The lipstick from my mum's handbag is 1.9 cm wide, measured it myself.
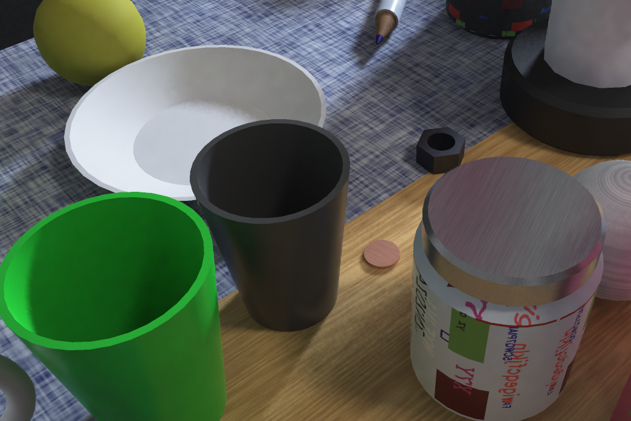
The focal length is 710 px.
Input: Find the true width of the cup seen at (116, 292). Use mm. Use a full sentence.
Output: The physical width of the cup seen at (116, 292) comes out to 69 mm.
